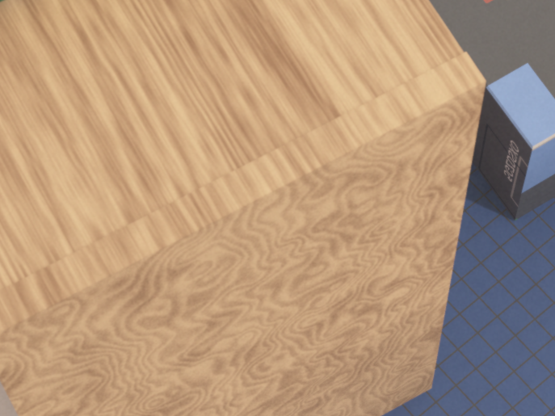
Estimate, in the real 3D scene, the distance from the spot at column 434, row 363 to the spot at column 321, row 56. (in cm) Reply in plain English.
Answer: 24.9 centimetres
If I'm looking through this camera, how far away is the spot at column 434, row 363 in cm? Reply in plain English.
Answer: 73.8 centimetres.
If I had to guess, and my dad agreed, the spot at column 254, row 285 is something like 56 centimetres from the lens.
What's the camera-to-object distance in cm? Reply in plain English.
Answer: The spot at column 254, row 285 sits about 55.7 centimetres away.
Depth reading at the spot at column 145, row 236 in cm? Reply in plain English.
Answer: 49.8 centimetres.
